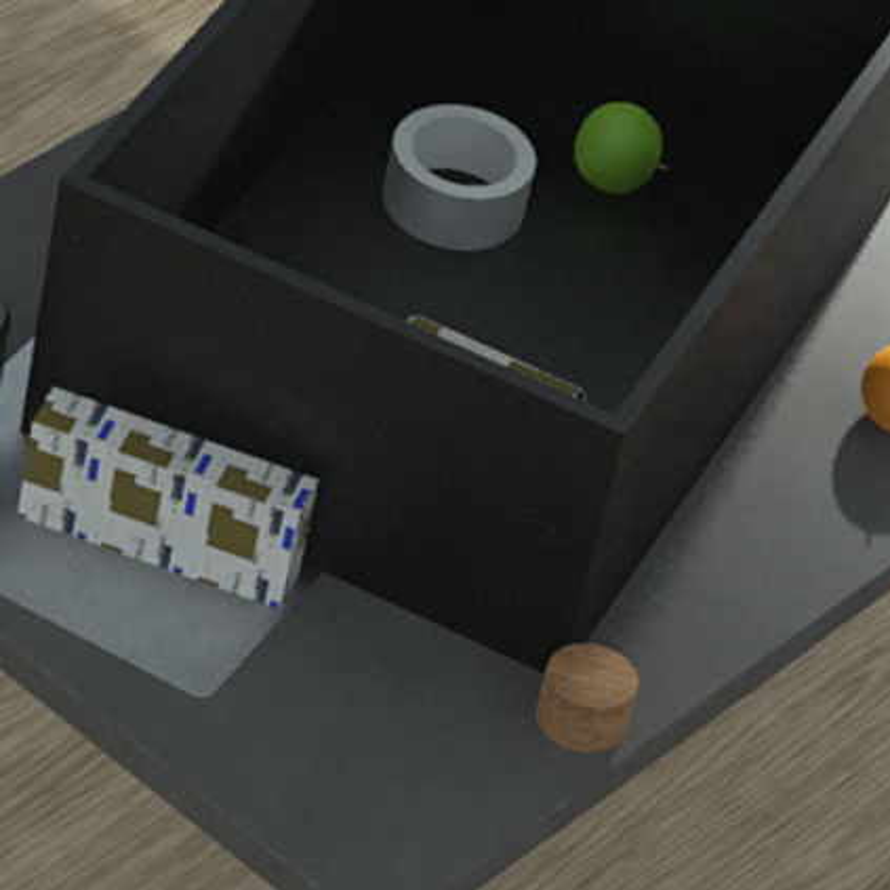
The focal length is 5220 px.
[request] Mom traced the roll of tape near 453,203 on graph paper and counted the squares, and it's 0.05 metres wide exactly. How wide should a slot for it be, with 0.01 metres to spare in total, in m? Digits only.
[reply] 0.06
